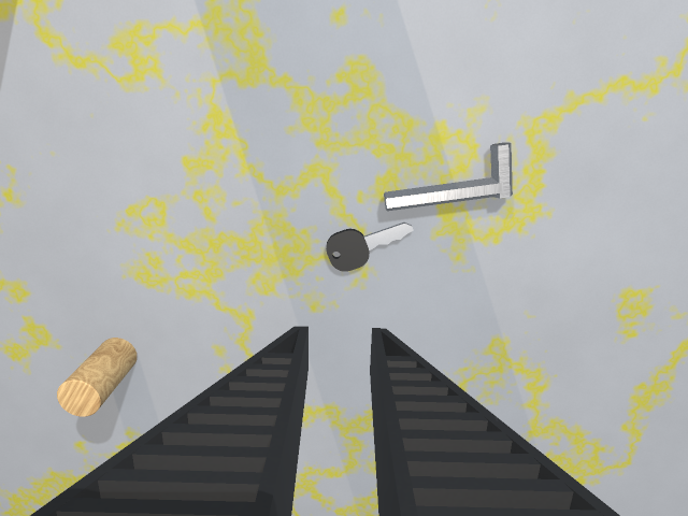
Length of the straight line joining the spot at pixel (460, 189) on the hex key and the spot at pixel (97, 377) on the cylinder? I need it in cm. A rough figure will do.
19 centimeters
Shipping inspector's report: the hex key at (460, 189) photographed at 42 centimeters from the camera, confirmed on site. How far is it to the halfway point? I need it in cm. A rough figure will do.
21 centimeters
